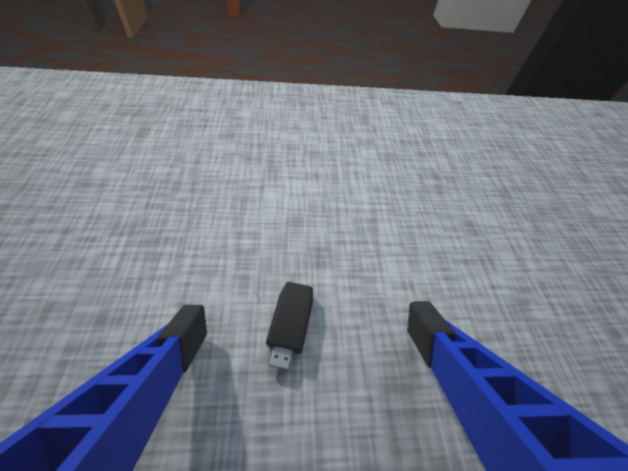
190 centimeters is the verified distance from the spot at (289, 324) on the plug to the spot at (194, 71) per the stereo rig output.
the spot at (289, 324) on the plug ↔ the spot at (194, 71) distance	190 centimeters
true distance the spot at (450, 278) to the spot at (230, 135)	14 centimeters
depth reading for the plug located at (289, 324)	10 centimeters
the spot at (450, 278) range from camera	13 centimeters
